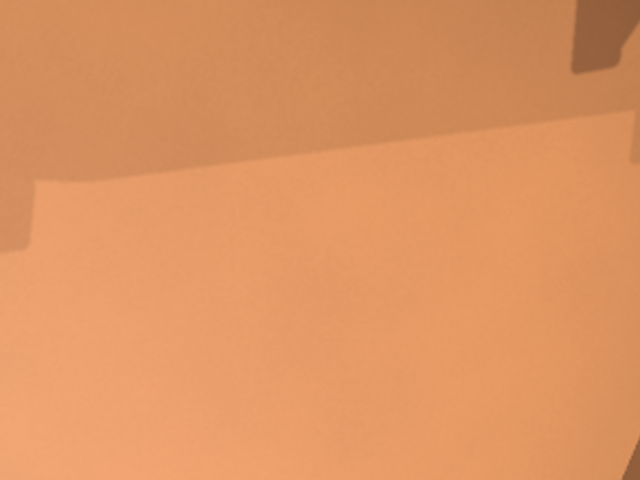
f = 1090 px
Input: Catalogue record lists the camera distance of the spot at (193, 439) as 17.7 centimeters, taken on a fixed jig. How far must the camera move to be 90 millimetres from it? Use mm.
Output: It works out to 87 millimetres.
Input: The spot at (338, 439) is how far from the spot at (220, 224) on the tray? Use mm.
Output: Straight line: 44 millimetres.
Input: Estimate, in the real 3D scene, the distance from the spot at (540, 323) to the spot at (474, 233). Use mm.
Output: I get 21 millimetres.
